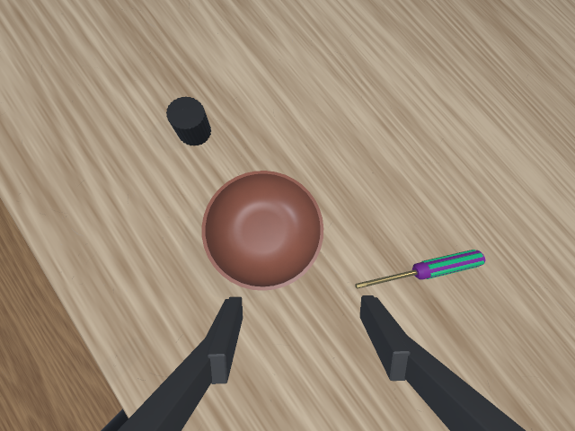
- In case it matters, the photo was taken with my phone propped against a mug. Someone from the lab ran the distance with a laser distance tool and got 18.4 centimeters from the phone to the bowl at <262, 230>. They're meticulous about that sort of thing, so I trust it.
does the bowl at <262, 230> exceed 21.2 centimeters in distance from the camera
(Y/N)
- N
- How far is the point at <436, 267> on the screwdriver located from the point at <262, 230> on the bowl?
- 13.4 centimeters
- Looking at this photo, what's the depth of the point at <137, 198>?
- 18.2 centimeters
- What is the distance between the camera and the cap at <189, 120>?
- 17.5 centimeters
